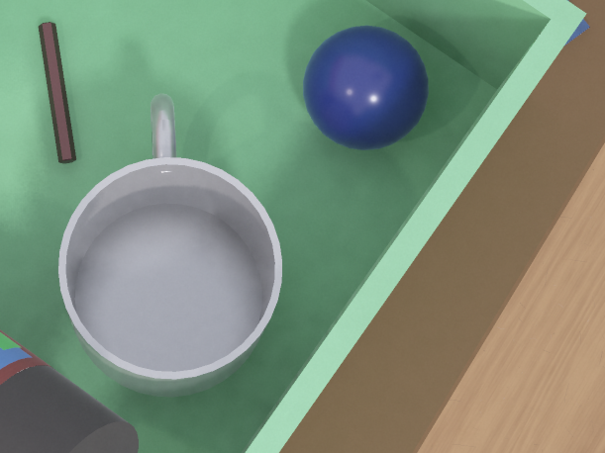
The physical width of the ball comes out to 55 mm.
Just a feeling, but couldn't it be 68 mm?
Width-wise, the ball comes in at 55 mm.
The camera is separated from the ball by 789 mm.
